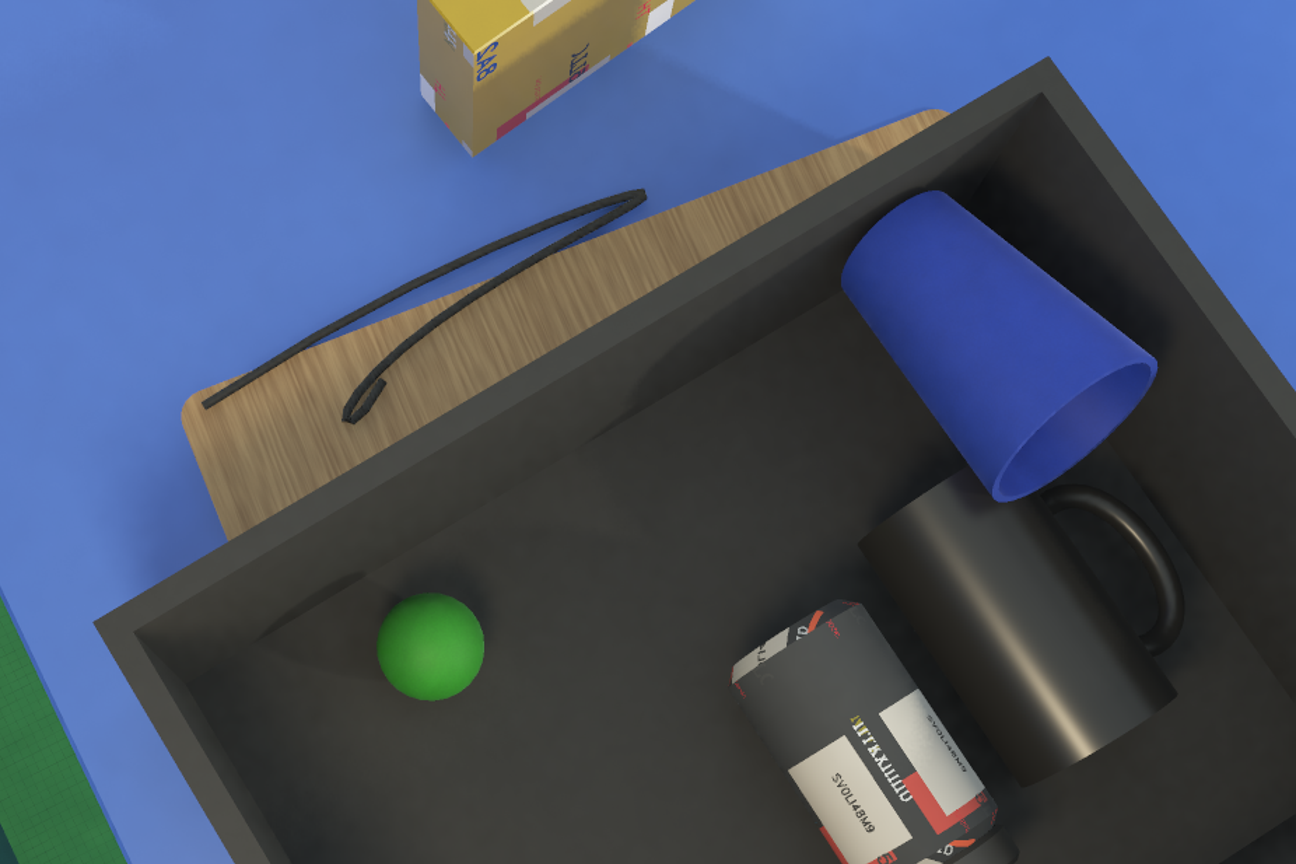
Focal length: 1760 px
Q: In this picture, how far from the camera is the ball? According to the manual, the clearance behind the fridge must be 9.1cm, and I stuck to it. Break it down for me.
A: Real size: about 4.1 cm
Edge pixels: (377, 646), (483, 646)
Size in pixels = 483 - 377 = 106 px
Distance = focal length * real size / size in pixels = 1760 * 4.1 / 106 = 68.1 cm
